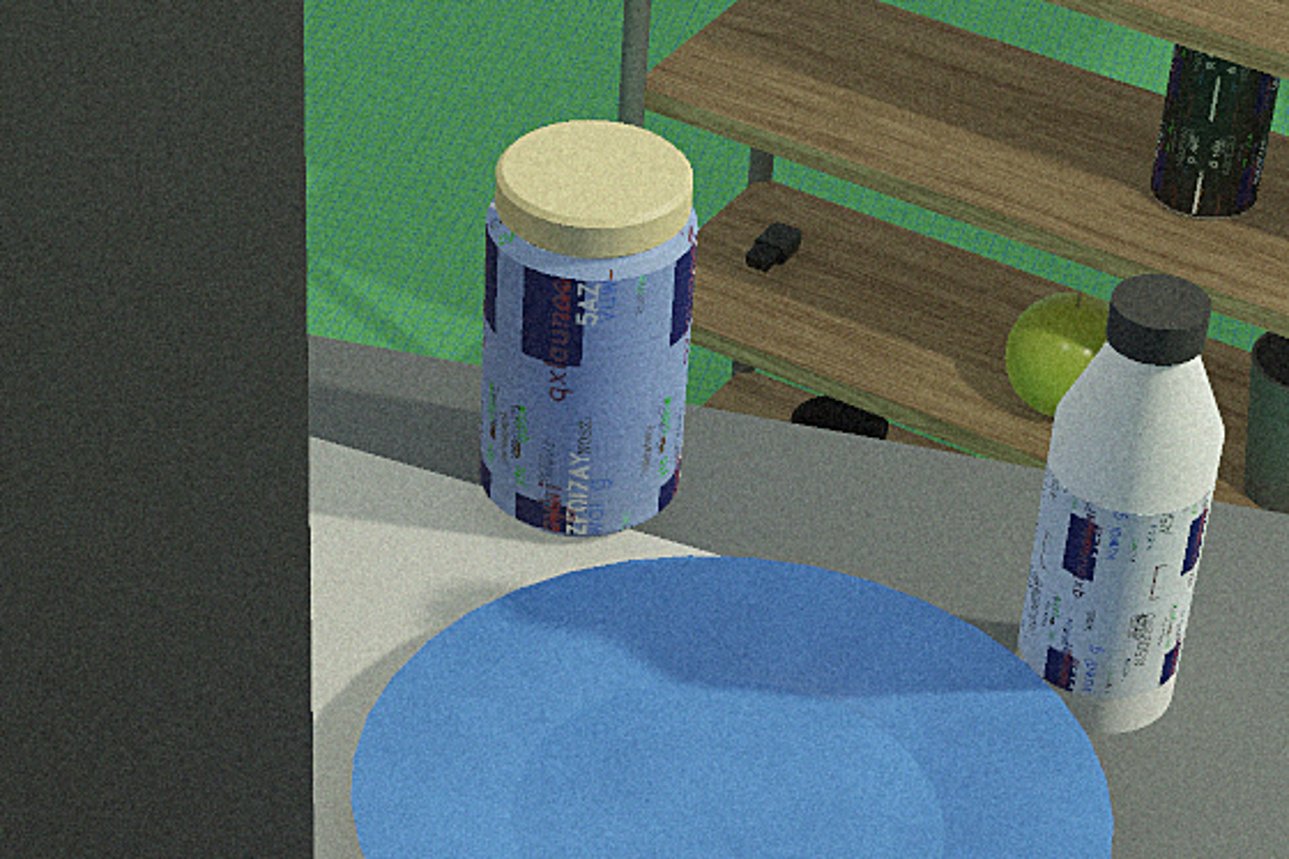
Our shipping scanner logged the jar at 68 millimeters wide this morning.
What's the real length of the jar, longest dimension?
139 millimeters

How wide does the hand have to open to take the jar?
68 millimeters

